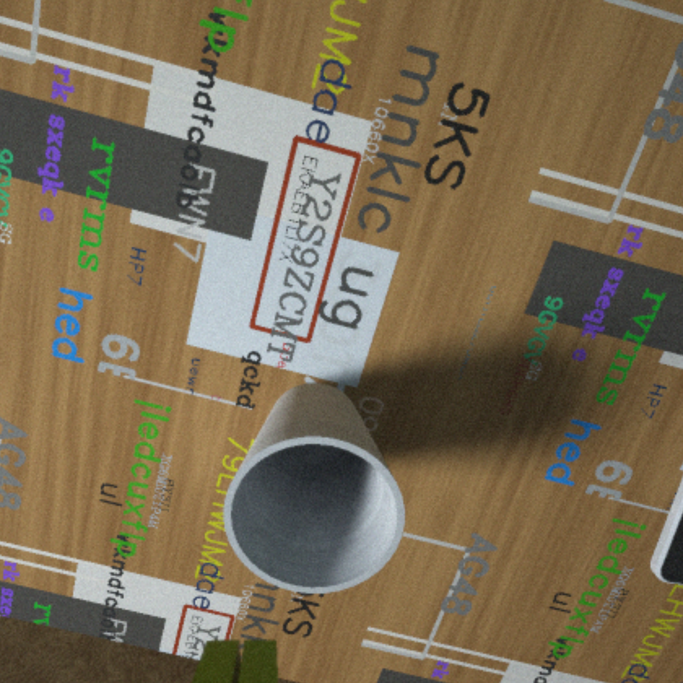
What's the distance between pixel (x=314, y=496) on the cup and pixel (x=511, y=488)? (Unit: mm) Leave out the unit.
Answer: 117
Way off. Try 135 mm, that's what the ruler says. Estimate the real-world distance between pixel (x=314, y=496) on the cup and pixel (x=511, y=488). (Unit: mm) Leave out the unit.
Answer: 135
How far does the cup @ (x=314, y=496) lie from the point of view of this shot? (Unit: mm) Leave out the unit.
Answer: 300
